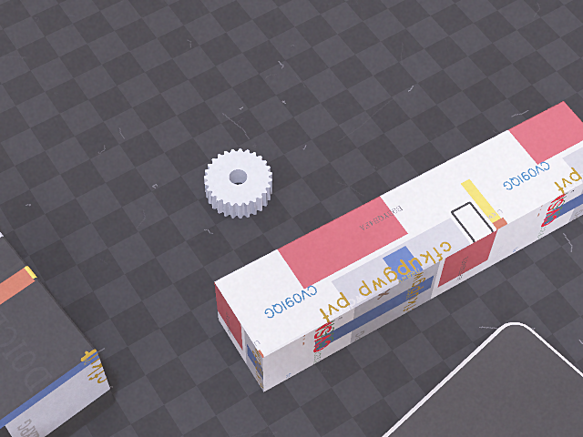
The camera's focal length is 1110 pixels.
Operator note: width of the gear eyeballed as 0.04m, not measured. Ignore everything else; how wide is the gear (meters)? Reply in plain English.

Probably around 0.03m.

